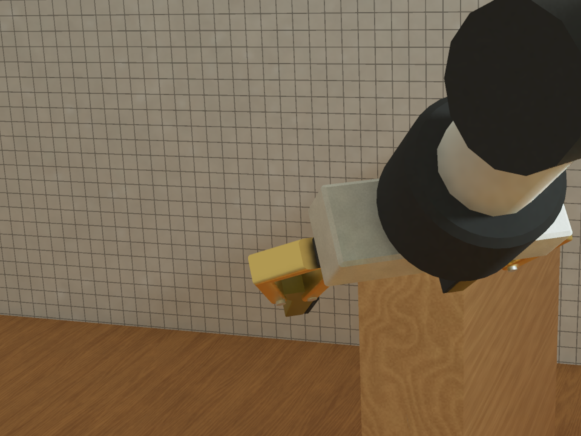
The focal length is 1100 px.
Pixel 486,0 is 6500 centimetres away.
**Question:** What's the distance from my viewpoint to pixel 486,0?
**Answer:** I think there's been a mix-up: it looks like 222.4 centimetres, not 6500 centimetres.

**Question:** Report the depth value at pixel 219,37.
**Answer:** ~241.9 centimetres

